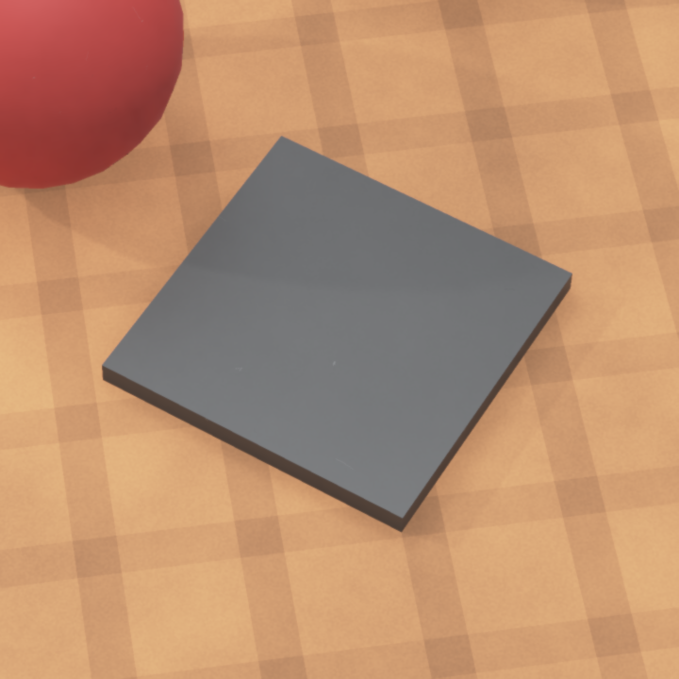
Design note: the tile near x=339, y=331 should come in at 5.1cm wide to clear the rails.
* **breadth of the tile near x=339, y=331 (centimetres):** 8.4
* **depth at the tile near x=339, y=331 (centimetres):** 78.5
